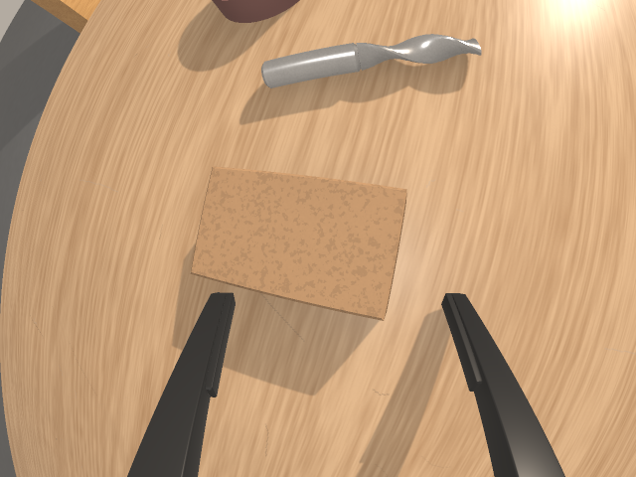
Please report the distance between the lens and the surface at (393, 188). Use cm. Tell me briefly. The depth of the surface at (393, 188) is 9.2 cm.
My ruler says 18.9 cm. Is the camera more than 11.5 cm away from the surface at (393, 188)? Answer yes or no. yes
